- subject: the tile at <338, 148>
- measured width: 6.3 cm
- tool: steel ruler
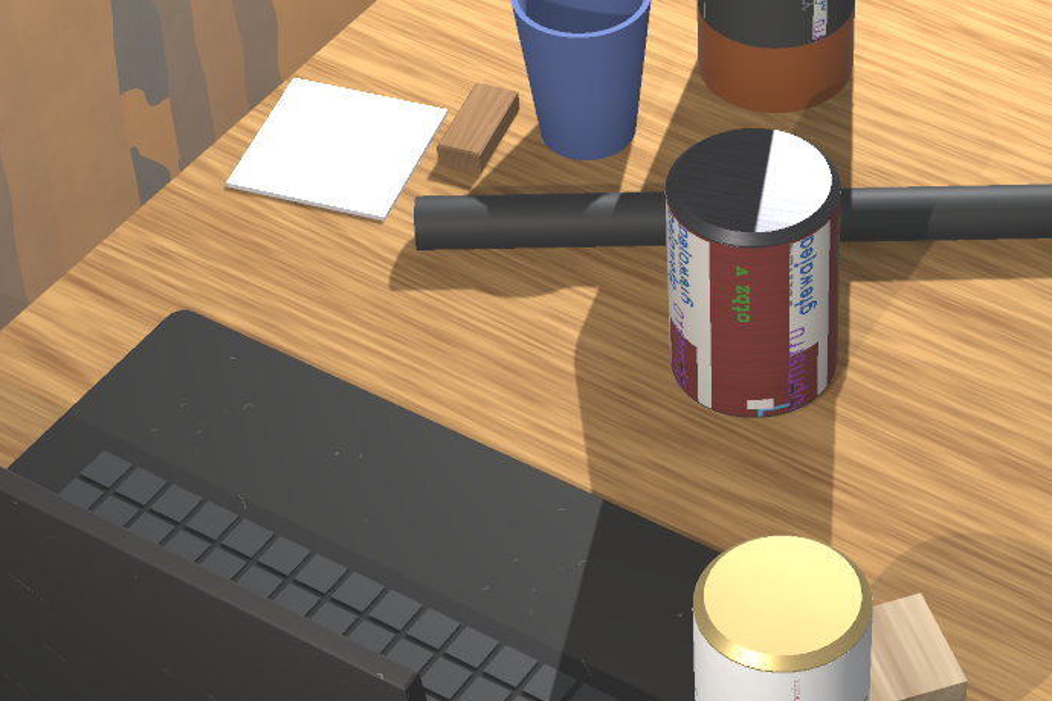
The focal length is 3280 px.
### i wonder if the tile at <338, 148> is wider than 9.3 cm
Nope.

